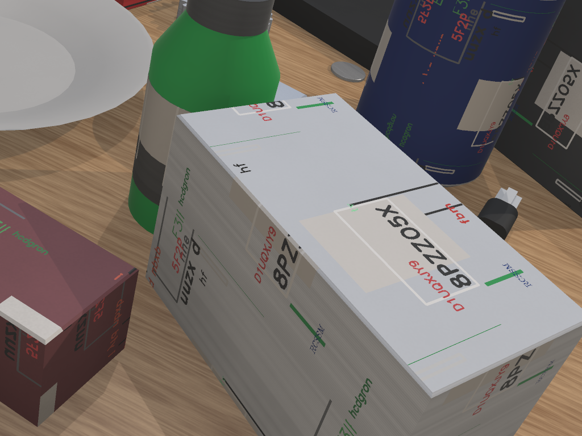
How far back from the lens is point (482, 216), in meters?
Looks like 0.37m.
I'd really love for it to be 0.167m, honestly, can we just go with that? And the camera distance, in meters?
0.37m or so.
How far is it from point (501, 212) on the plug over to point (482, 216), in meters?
Straight line: 0.012m.
